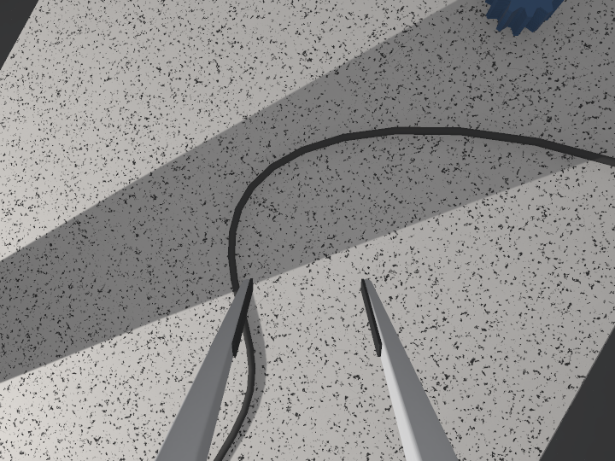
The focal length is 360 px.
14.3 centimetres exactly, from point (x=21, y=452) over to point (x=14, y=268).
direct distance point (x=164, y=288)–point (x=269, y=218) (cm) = 9.7
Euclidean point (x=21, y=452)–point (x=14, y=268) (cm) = 14.3
